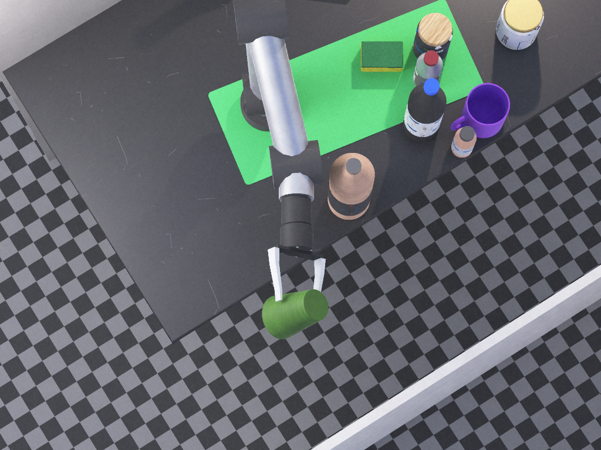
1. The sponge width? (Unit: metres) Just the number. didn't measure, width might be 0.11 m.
0.09
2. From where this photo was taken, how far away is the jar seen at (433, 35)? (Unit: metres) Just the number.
3.68
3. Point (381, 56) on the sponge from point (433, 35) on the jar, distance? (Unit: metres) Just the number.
0.15
